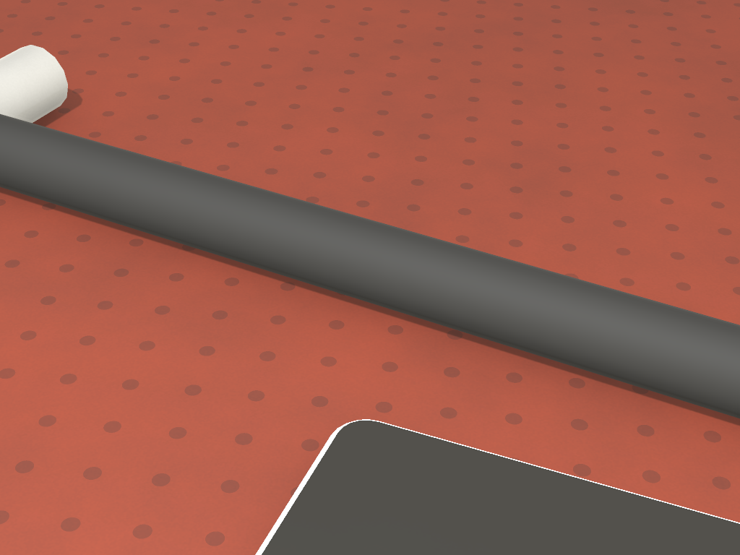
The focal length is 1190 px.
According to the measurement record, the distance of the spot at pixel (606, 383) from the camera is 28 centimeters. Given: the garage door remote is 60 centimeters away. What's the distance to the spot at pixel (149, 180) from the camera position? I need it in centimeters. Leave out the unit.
31.5
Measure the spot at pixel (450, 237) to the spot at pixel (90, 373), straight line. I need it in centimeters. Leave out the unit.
10.8
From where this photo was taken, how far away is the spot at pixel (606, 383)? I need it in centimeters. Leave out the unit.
28
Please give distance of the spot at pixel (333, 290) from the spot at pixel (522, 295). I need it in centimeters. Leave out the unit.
5.2
